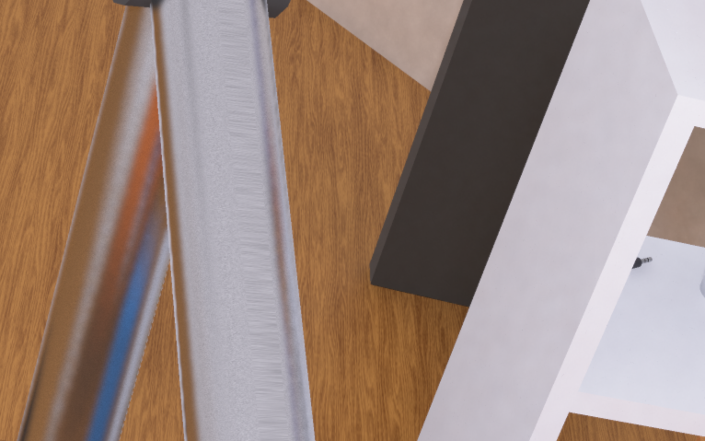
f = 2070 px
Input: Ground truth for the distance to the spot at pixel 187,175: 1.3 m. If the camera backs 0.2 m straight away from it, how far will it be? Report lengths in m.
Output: 1.5 m
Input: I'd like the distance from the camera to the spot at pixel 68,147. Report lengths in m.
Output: 4.77 m
